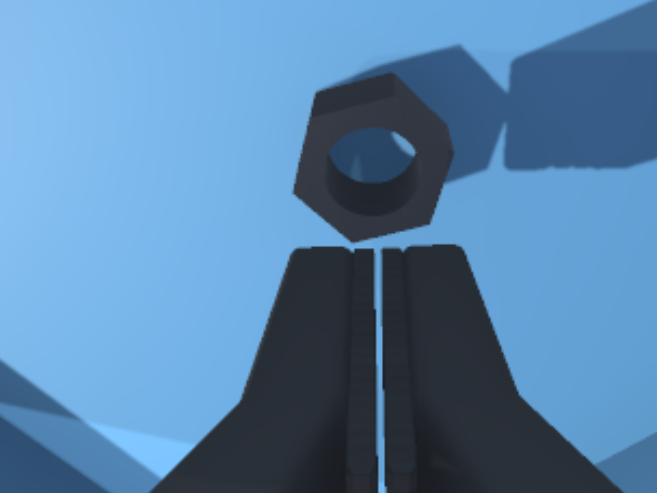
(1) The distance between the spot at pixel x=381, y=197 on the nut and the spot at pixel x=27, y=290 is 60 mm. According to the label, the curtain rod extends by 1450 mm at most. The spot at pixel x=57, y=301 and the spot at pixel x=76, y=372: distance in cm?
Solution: 1.5 centimeters
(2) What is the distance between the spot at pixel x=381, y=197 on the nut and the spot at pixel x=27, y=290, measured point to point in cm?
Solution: 6 centimeters
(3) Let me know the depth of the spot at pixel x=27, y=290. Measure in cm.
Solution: Depth: 12.2 centimeters.
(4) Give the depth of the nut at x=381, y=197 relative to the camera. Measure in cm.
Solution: It's 10.4 centimeters away.
